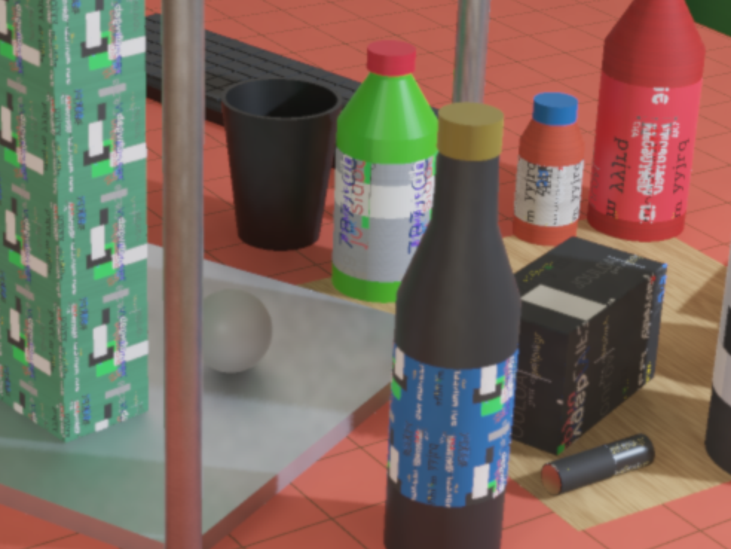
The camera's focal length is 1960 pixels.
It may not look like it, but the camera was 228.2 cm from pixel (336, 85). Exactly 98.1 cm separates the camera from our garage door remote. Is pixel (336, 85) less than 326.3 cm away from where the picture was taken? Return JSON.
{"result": true}
